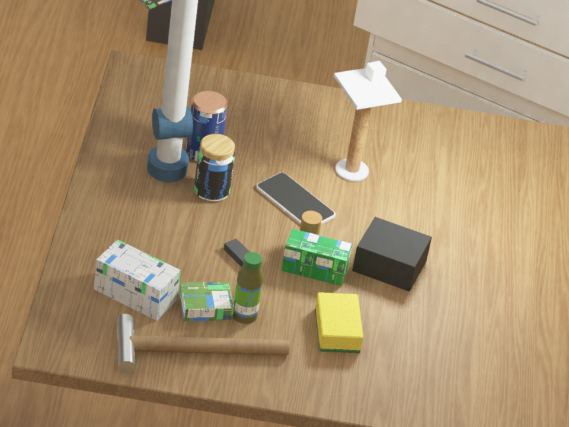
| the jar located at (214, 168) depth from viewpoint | 11.8 feet |
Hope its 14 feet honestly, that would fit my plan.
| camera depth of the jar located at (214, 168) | 11.8 feet |
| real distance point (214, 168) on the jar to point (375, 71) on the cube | 1.1 feet |
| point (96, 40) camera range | 18.3 feet |
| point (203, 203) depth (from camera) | 12 feet |
